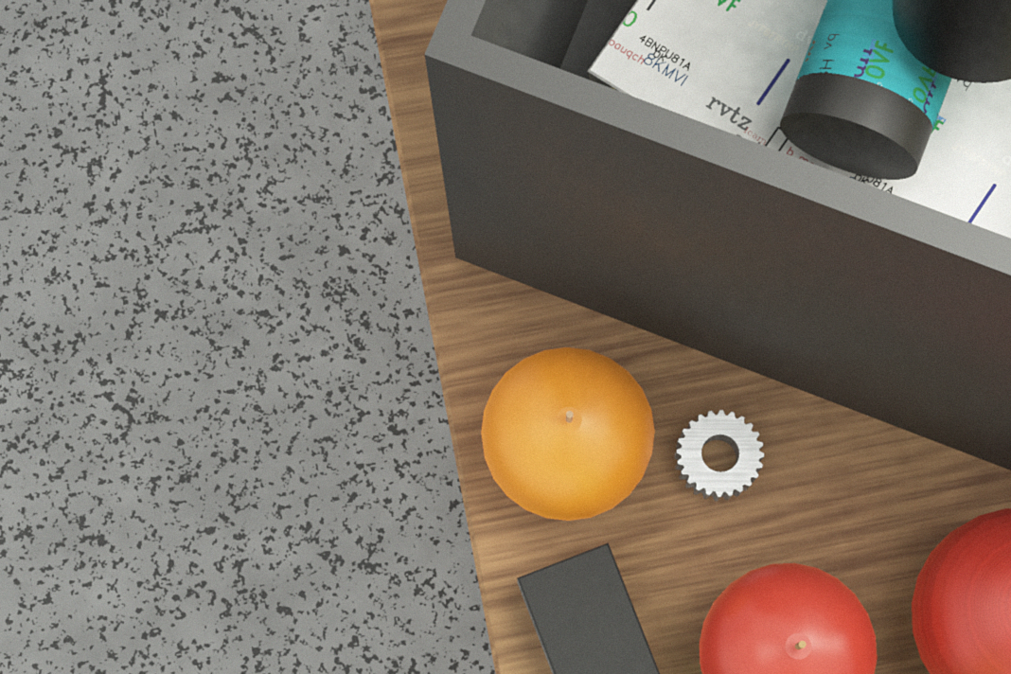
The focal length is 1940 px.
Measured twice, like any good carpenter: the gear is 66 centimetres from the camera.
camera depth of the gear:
66 centimetres
